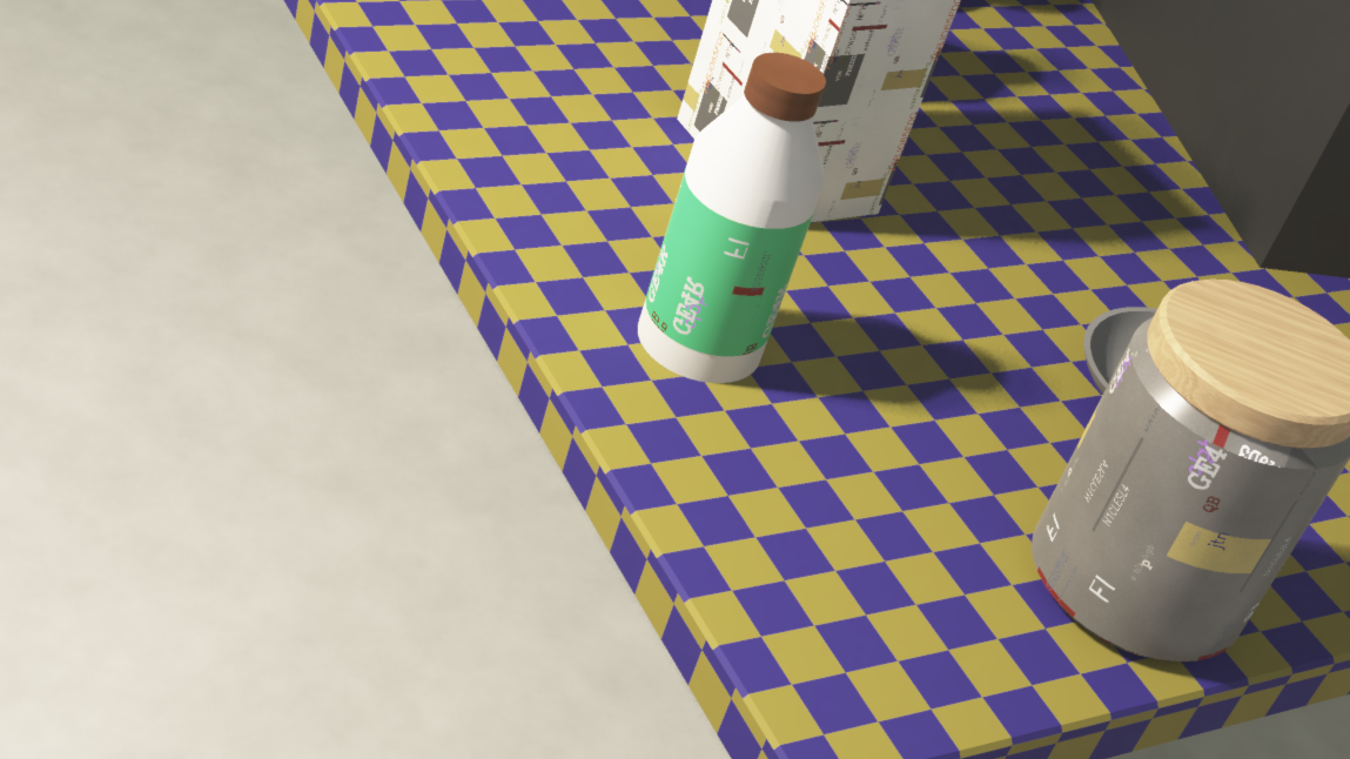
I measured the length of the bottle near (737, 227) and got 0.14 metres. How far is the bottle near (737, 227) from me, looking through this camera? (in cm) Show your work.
Real span = 14.0 cm, as given
Endpoints: (687, 377), (794, 56)
Apparent span = sqrt((794 - 687)^2 + (377 - 56)^2) = 338 px
Focal length ≈ 1950 px
Distance from the camera = focal length * real span / apparent span = 1950 * 14.0 / 338 = 80.8 cm
